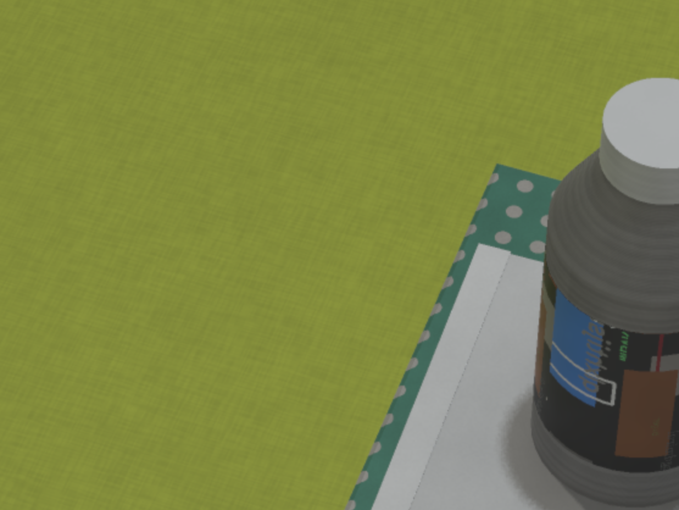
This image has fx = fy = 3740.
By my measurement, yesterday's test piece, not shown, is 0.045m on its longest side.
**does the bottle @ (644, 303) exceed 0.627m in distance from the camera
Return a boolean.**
true

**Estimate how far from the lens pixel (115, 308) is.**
Roughly 2.254m from the viewpoint.

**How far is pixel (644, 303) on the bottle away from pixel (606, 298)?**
Approximately 0.01m.

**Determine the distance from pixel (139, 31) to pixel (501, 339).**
Estimated: 1.414m.

